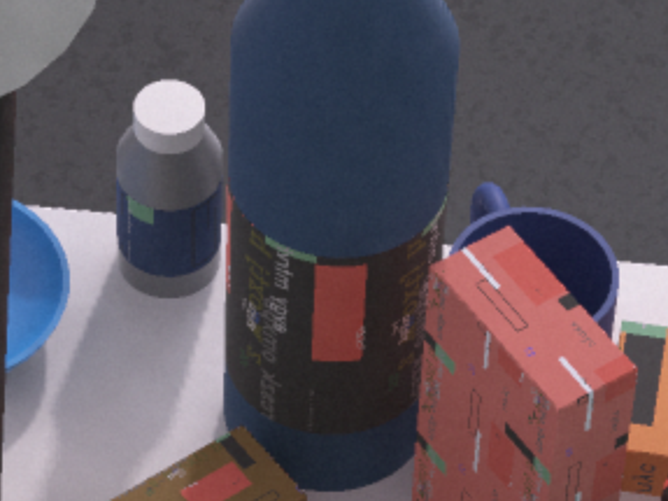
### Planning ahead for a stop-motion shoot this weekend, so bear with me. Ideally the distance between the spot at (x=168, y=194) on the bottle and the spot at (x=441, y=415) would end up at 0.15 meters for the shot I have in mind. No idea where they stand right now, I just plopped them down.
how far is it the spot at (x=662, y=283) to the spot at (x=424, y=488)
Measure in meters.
0.18 meters.

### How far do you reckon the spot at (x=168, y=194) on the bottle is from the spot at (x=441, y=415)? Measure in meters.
0.18 meters.

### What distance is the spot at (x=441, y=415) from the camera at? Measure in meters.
1.7 meters.

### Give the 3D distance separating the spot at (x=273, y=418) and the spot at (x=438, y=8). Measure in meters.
0.22 meters.

